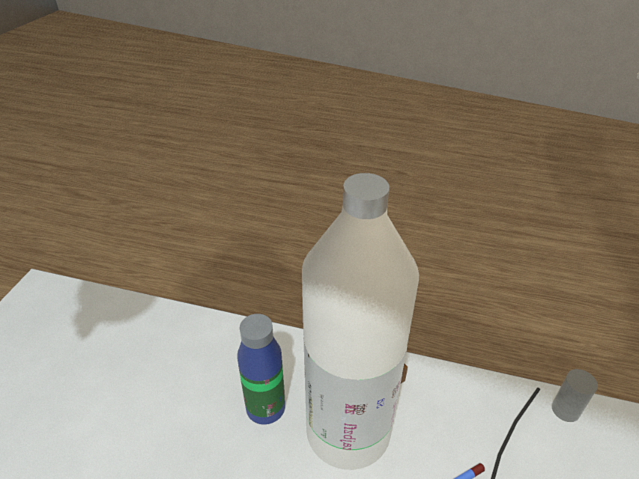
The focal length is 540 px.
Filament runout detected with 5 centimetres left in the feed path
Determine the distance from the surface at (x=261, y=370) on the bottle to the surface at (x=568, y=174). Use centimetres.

221.8 centimetres

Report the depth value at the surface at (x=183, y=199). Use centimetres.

221.5 centimetres

